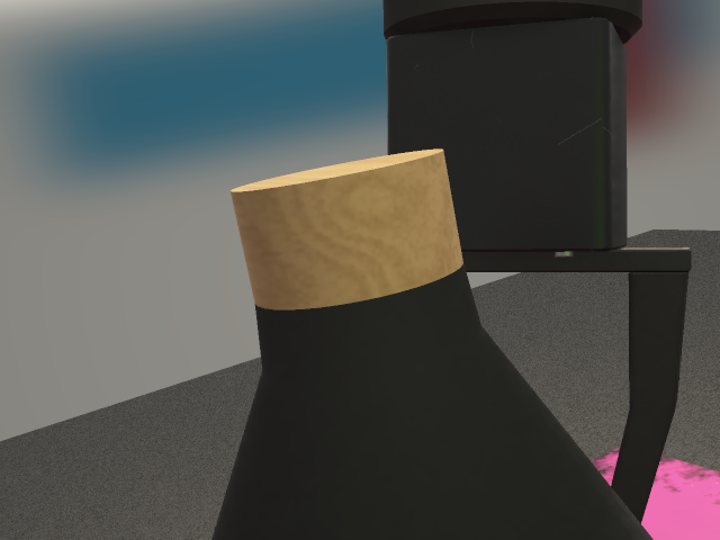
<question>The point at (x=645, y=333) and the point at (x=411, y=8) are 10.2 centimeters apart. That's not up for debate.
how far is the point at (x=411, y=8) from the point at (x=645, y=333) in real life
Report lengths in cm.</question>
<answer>10.2</answer>
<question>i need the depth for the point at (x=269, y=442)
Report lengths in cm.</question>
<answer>12.1</answer>
